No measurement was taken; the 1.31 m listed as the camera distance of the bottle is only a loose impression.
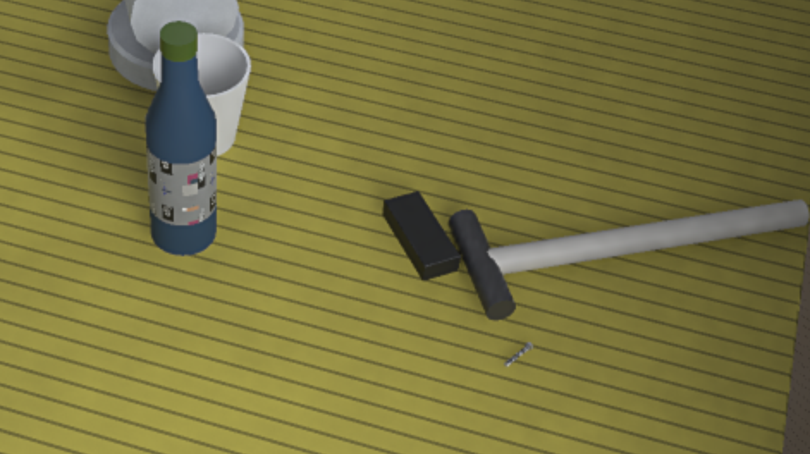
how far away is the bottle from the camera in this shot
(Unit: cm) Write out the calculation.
Physical size: about 5.7 cm
Edge pixels: (147, 138), (215, 138)
Size in the image = 215 - 147 = 68 px
Focal length: about 1450 px
Depth = focal length * physical size / size in the image = 1450 * 5.7 / 68 = 121.5 cm
